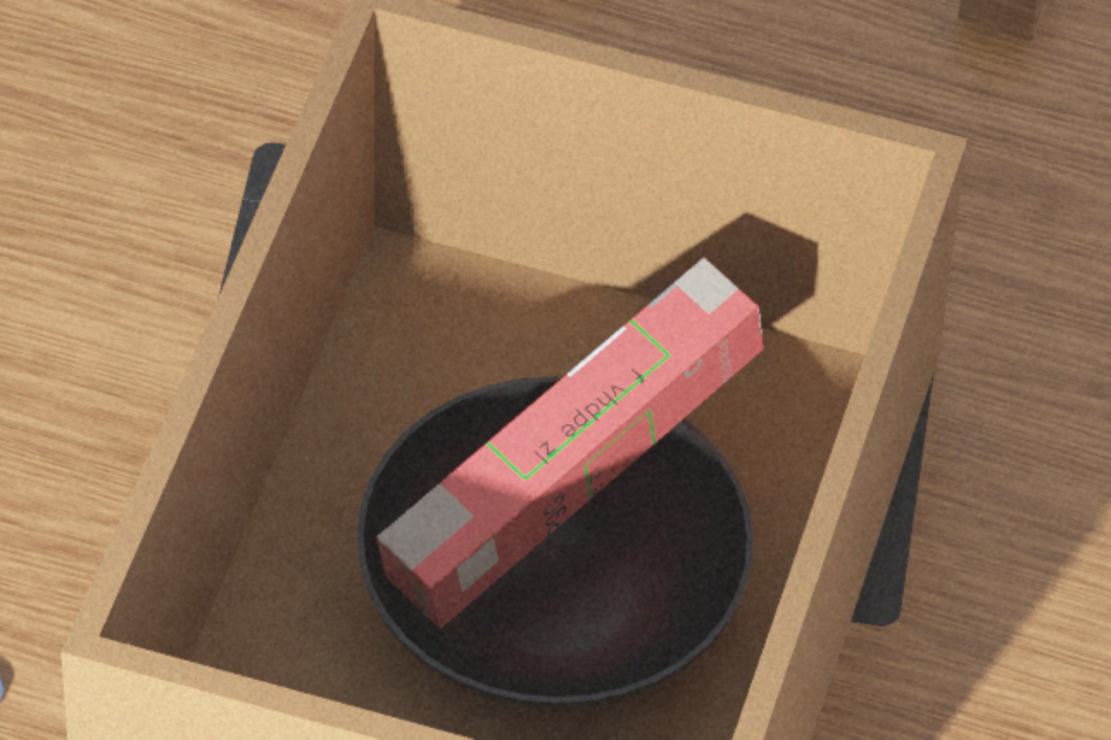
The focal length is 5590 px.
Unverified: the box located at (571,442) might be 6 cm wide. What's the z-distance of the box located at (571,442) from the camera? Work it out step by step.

Actual size ≈ 5.3 cm
Edge pixels: (537, 400), (608, 482)
Size in the image = √((608 − 537)² + (482 − 400)²) = 108 px
Distance from the camera = focal length × actual size / size in the image = 5590 × 5.3 / 108 = 274.3 cm
